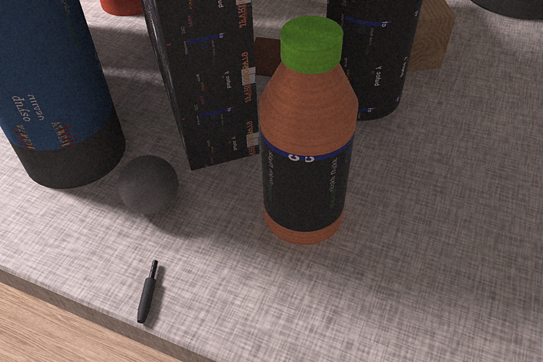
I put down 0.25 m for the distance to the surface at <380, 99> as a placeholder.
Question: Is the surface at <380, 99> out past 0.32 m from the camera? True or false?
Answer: true

